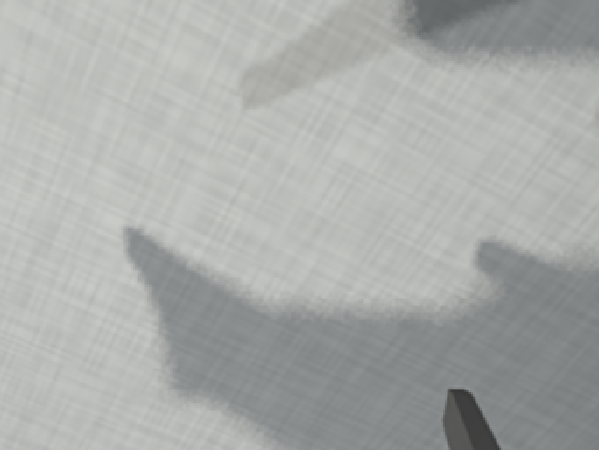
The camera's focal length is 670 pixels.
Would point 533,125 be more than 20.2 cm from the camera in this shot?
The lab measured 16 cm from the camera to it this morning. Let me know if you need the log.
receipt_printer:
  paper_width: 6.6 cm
No.
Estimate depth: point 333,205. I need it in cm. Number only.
17
